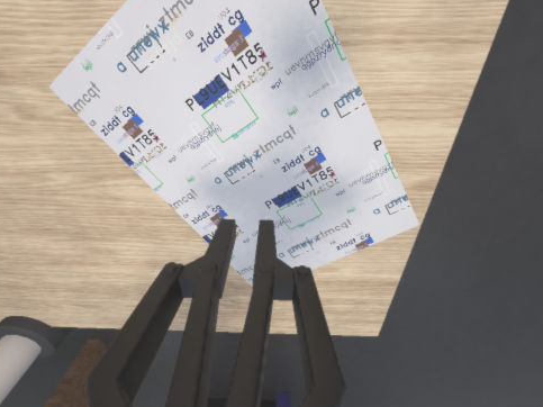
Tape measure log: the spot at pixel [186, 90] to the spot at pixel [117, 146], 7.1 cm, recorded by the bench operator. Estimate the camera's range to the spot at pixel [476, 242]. 94.5 cm
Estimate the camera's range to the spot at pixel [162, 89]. 16.9 cm
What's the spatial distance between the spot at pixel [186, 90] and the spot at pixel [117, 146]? 7.1 cm
